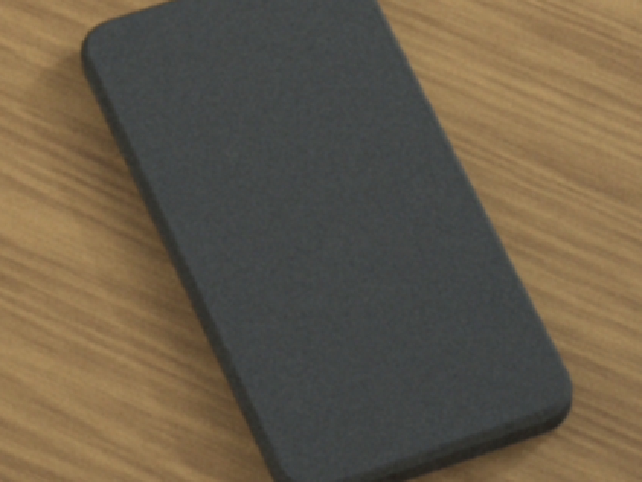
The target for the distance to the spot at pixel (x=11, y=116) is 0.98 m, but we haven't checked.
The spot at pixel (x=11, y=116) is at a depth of 1.29 m.
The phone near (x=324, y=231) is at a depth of 1.26 m.
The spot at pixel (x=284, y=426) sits 1.22 m from the camera.
